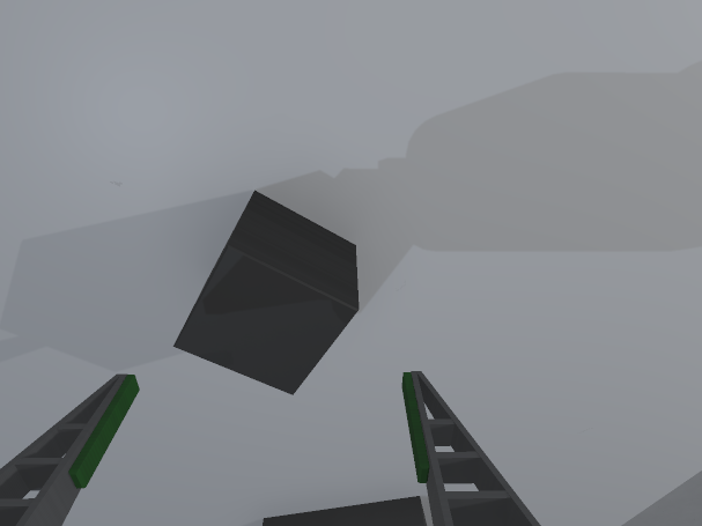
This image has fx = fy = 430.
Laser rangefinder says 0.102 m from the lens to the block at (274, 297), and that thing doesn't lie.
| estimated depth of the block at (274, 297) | 0.102 m |
